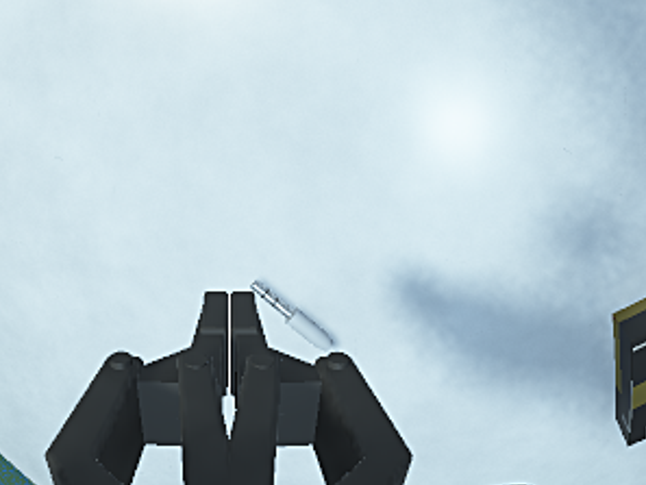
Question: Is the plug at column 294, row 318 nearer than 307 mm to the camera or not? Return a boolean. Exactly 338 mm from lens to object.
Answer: False

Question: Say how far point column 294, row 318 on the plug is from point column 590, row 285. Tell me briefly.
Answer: I get 232 mm.

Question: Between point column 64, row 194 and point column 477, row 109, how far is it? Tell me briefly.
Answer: 325 mm

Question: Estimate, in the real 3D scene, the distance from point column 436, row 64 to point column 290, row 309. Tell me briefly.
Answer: It comes to 201 mm.

